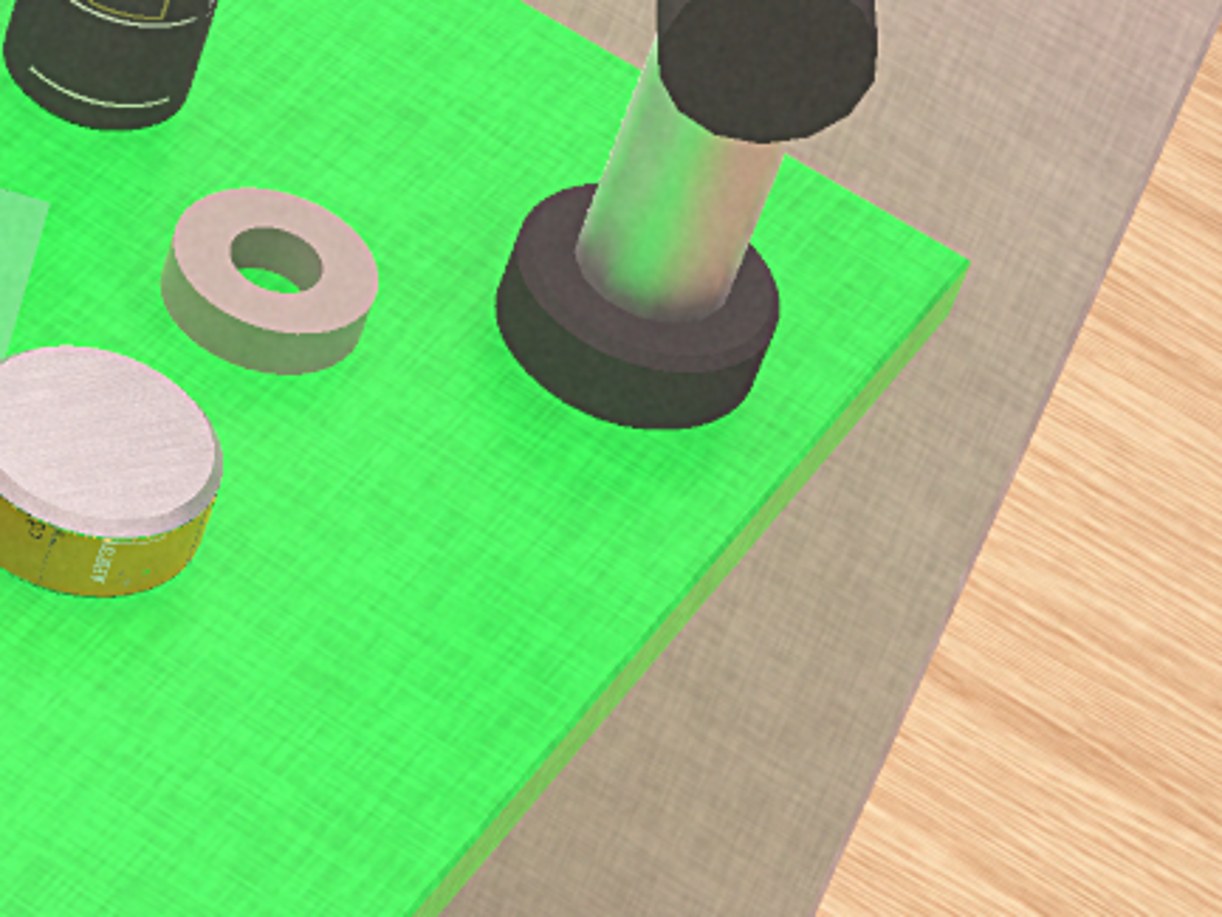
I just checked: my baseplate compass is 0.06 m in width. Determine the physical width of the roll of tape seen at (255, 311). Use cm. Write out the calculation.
Distance ≈ 208.9 cm
Edges: (169, 246), (366, 316)
Size in pixels = √((366 − 169)² + (316 − 246)²) = 209 px
Focal length ≈ 6340 px
Physical size = distance × size in pixels / focal length = 208.9 × 209 / 6340 = 6.9 cm
